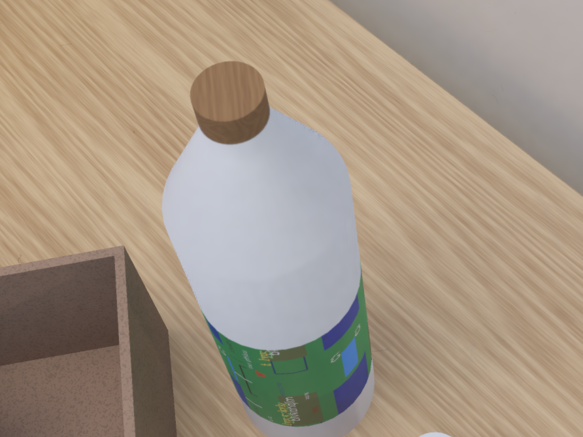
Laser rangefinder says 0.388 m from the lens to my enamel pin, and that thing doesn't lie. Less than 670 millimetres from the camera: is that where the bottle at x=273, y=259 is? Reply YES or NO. YES
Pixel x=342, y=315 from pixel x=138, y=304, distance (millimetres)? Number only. 150
